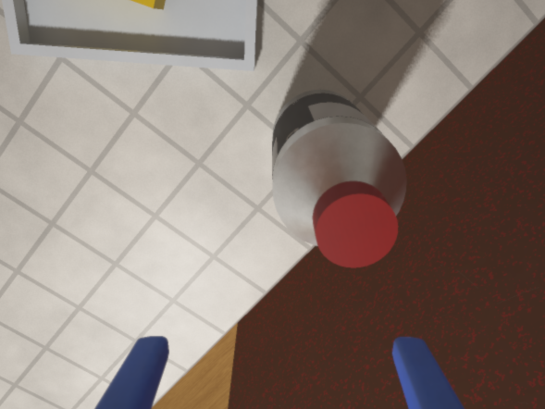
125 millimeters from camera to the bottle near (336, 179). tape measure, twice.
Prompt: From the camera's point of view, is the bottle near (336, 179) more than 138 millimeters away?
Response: no

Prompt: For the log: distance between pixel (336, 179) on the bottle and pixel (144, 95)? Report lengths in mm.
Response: 123 millimeters

